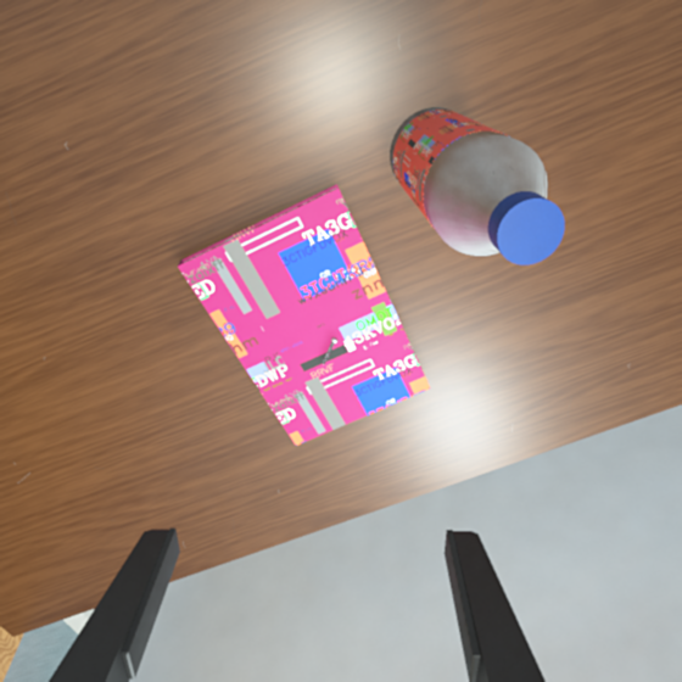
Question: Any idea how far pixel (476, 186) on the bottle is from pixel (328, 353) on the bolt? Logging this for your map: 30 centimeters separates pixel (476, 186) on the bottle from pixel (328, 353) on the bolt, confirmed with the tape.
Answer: The vector from pixel (476, 186) on the bottle to pixel (328, 353) on the bolt has a length of 30 centimeters.

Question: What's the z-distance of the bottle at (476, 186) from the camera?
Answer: The depth of the bottle at (476, 186) is 35.2 centimeters.

